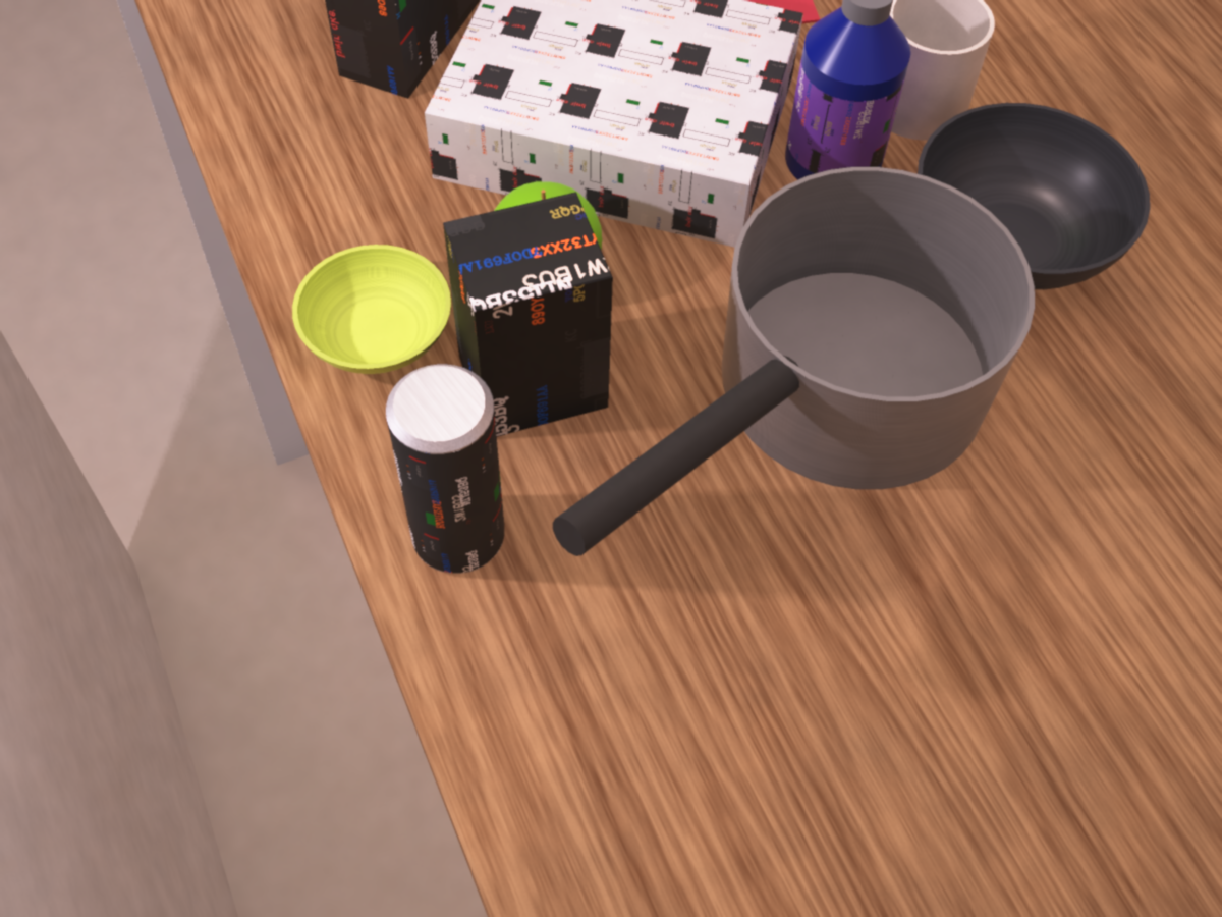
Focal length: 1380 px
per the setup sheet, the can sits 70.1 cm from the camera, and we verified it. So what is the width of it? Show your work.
Depth ≈ 70.1 cm (from the question)
Edge pixels: (398, 477), (497, 460)
Span in the image = √((497 − 398)² + (477 − 460)²) = 100 px
Actual span = depth × span in the image / focal length = 70.1 × 100 / 1380 = 5.1 cm
